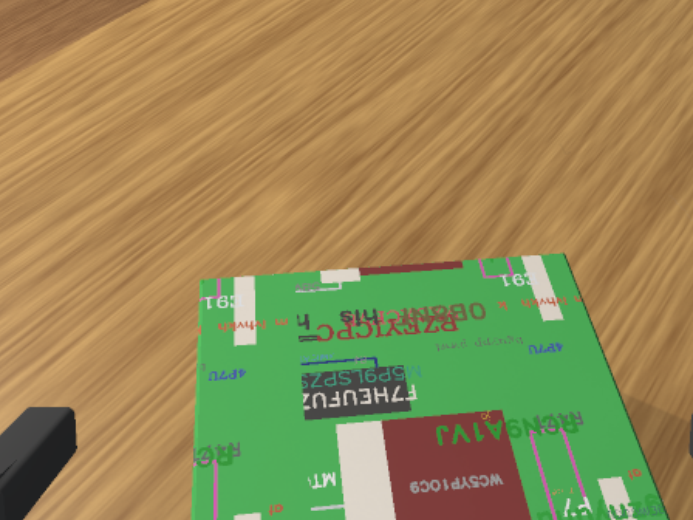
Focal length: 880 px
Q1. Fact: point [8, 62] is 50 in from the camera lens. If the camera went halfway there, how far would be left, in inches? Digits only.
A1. 25

